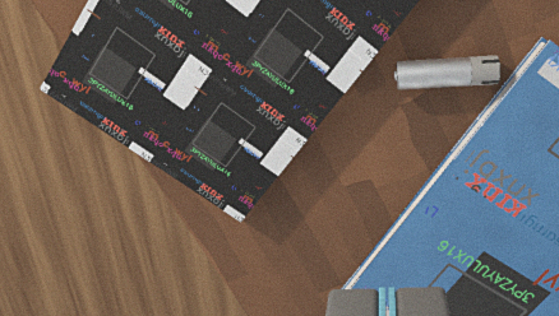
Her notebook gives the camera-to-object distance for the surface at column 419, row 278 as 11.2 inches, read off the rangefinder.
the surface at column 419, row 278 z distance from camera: 11.2 inches.
